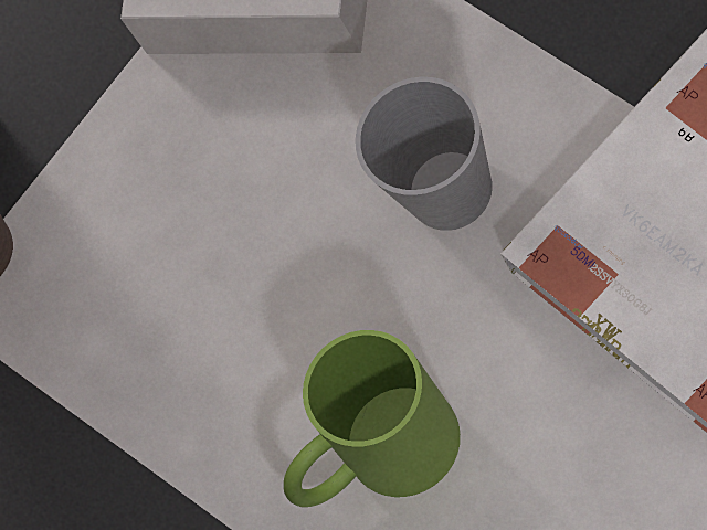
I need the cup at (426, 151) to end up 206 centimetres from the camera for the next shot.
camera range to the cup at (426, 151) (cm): 191
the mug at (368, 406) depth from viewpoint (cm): 187
